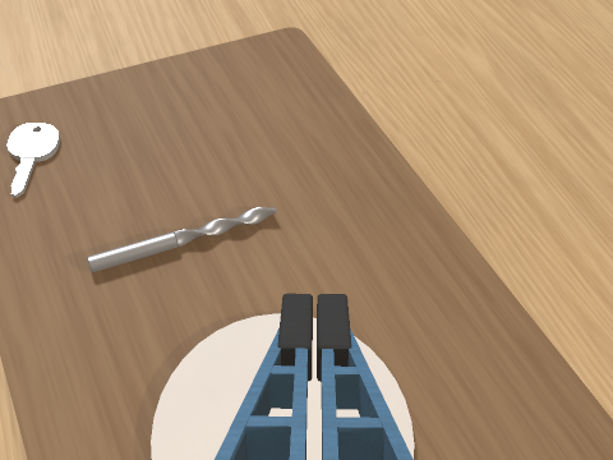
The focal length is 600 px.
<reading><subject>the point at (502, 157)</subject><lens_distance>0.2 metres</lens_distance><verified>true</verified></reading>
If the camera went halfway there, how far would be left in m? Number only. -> 0.1
